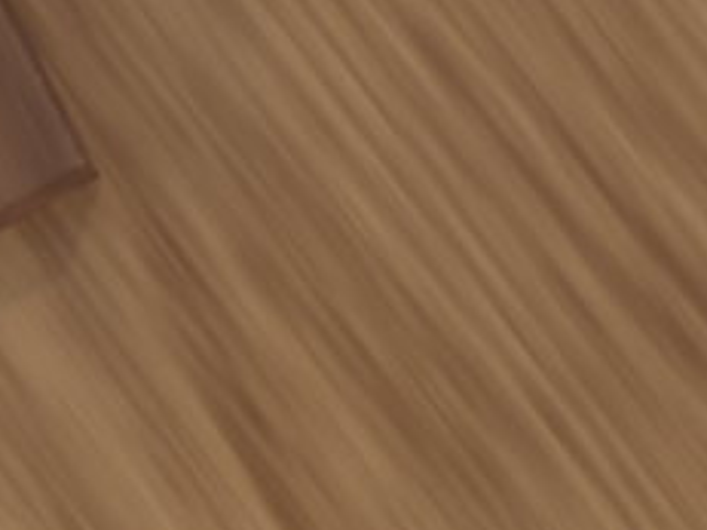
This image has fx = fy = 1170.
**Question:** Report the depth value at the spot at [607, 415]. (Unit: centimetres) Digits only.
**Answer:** 17.4

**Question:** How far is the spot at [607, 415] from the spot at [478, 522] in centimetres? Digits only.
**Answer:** 2.4

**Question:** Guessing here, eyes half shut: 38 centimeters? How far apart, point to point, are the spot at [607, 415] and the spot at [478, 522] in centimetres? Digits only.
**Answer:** 2.4

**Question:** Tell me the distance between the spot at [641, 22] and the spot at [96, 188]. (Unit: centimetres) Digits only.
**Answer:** 8.2

